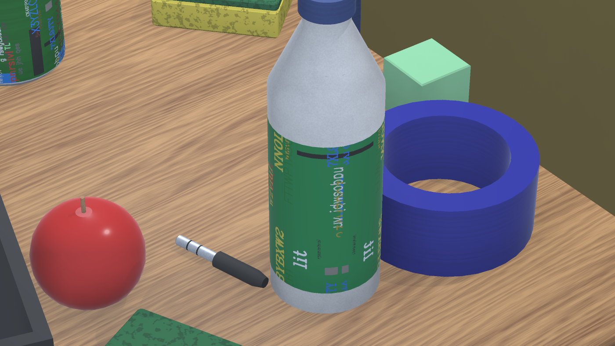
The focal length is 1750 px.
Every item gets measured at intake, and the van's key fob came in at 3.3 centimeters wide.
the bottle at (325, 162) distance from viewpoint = 91.7 centimeters.
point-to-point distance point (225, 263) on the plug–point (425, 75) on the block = 19.2 centimeters.
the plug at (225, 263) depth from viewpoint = 100.3 centimeters.
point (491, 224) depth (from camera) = 99 centimeters.
